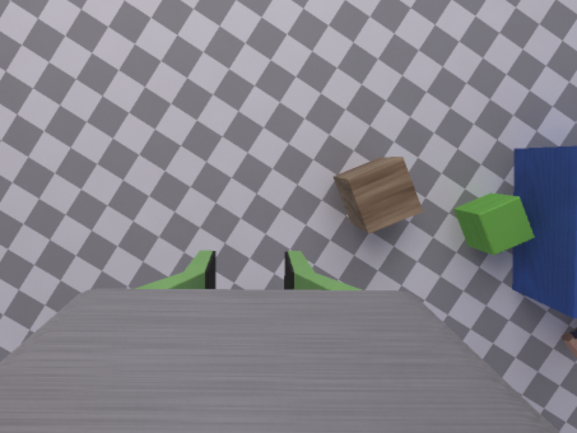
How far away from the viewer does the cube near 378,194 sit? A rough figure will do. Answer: 24 centimetres
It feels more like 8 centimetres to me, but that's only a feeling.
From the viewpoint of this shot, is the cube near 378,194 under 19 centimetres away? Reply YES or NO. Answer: NO
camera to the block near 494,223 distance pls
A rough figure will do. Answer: 26 centimetres
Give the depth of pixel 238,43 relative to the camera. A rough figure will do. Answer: 25 centimetres
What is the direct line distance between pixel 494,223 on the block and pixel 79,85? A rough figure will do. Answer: 29 centimetres
